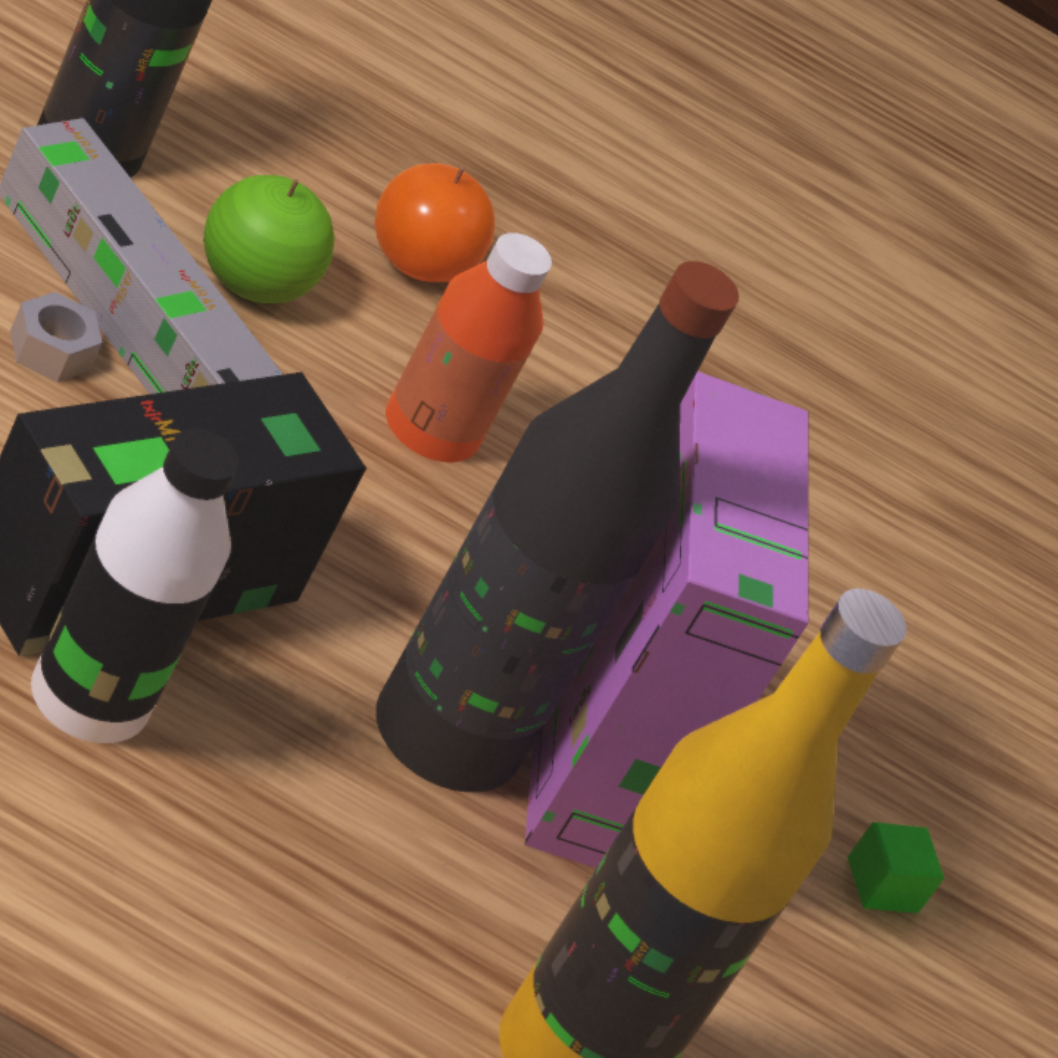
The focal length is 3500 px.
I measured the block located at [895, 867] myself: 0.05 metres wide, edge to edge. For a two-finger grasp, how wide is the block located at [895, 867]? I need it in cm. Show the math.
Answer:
Actual span = 5.0 cm (as stated)
Answer: 5.0 cm
